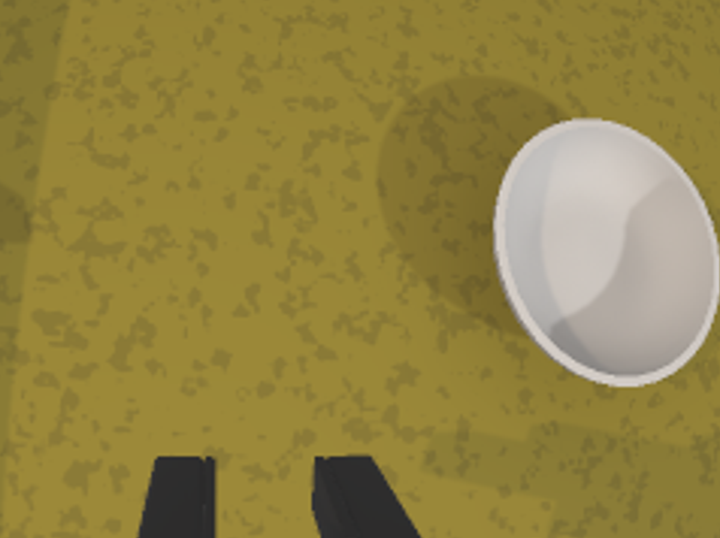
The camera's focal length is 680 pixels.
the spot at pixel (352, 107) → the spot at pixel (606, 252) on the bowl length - 10 cm.
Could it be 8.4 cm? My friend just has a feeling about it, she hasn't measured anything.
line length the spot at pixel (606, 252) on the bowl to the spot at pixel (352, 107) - 10 cm.
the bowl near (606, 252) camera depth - 22.6 cm.
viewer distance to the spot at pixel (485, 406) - 20.8 cm.
